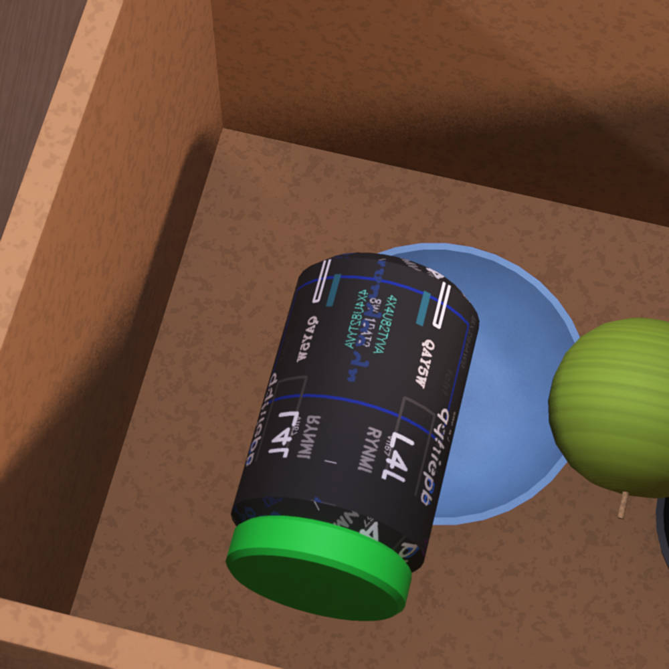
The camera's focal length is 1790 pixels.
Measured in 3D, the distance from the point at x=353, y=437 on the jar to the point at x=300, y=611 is 4.4 inches.
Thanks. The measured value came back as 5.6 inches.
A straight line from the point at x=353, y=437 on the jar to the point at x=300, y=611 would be 5.6 inches long.
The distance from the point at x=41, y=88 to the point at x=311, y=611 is 49.4 inches.
